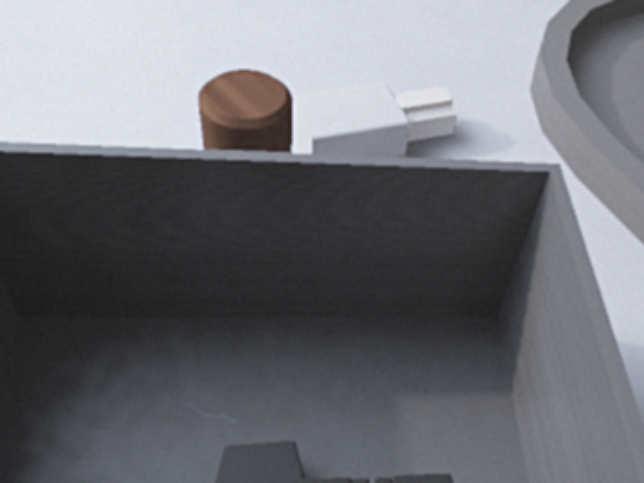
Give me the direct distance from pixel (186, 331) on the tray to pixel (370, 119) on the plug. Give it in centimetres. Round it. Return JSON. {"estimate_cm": 7}
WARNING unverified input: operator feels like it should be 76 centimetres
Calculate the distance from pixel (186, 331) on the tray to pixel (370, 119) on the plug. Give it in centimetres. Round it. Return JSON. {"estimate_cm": 7}
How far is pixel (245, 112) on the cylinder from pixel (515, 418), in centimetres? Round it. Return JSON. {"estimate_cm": 8}
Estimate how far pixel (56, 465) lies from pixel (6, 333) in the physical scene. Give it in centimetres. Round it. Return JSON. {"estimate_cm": 3}
